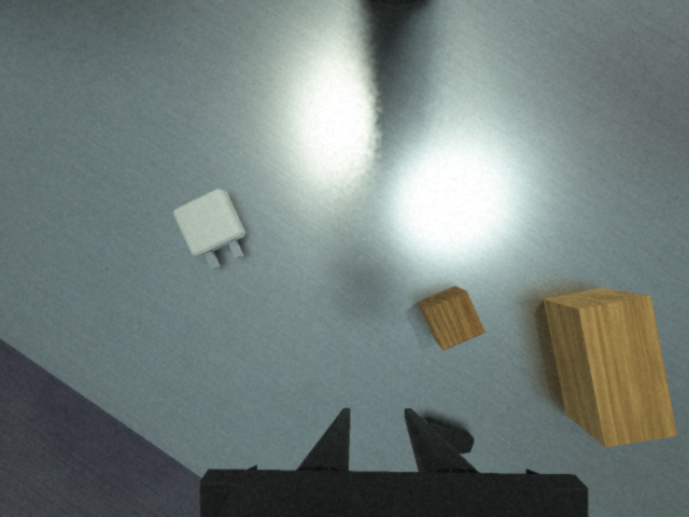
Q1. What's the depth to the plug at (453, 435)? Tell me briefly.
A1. Estimated at 26.6 centimetres.

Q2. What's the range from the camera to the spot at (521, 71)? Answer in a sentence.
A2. The depth is 26.3 centimetres.

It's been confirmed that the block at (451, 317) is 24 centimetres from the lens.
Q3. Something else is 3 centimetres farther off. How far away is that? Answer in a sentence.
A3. It works out to 27 centimetres.

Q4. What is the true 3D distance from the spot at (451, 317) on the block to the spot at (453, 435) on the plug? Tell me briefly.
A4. Straight line: 10.5 centimetres.

